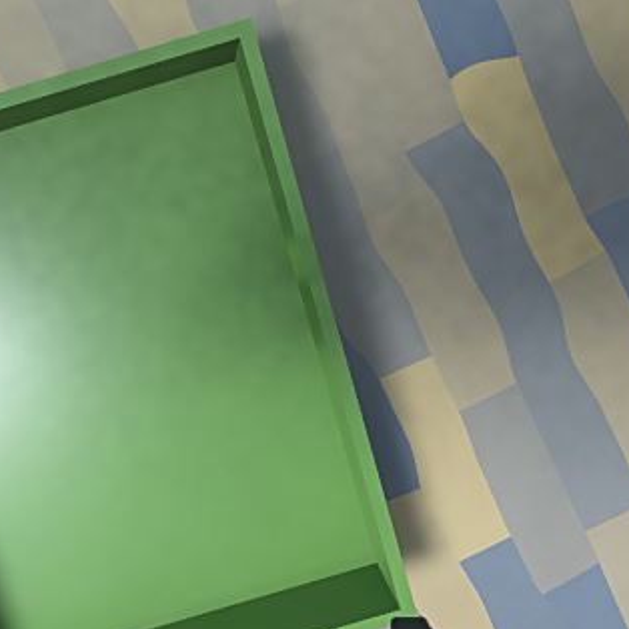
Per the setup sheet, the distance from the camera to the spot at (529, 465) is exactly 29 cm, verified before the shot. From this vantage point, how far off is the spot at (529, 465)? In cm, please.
29
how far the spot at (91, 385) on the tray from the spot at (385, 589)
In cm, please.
12
